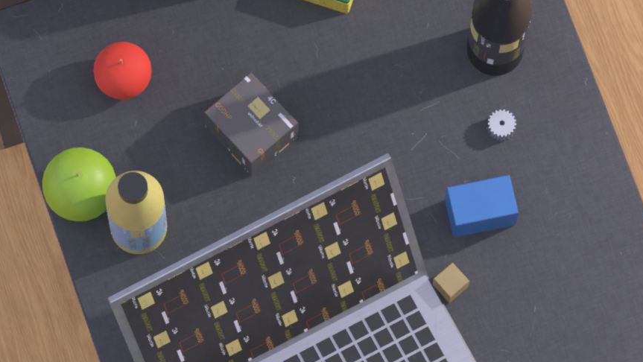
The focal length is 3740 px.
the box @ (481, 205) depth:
3.85 m
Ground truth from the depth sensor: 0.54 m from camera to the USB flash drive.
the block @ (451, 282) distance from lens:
3.86 m
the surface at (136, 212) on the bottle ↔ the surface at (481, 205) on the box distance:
0.36 m
